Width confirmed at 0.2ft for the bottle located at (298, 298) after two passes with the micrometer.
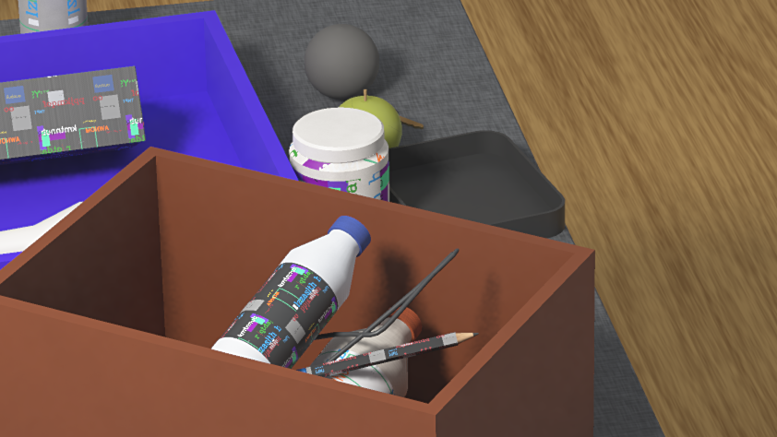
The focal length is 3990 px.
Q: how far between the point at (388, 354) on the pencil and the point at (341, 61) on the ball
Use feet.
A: 2.4ft.
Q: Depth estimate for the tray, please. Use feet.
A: 12.8ft.
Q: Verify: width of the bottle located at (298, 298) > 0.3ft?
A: No.
